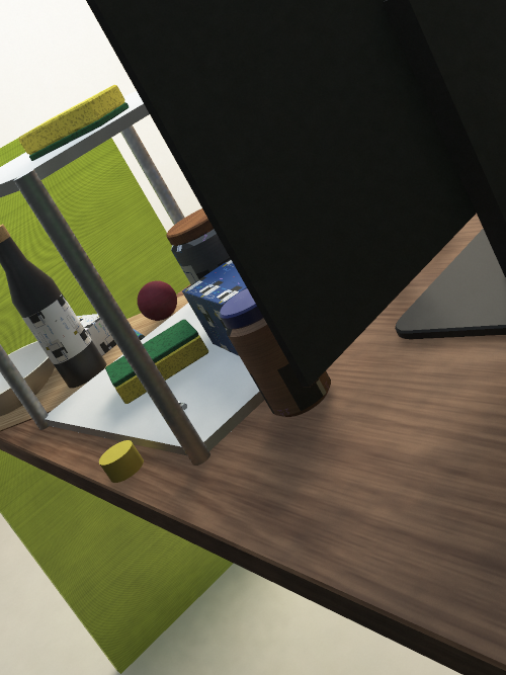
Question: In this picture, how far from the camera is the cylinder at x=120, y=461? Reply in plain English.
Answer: It's about 834 millimeters away.

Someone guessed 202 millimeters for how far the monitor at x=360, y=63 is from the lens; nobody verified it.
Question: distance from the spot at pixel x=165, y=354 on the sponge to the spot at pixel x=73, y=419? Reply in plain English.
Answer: About 145 millimeters apart.

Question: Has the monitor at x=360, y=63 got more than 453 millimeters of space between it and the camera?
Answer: yes

